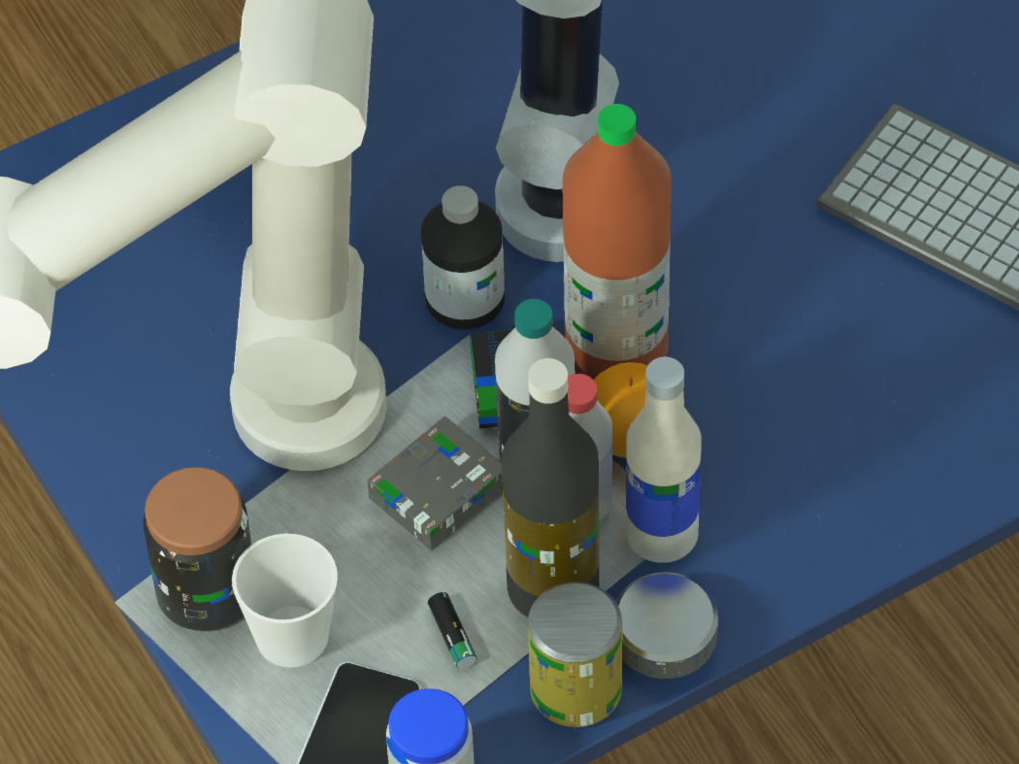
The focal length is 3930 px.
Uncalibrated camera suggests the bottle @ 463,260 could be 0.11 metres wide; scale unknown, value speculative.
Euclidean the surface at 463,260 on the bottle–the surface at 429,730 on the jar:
0.45 metres
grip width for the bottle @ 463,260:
0.07 metres
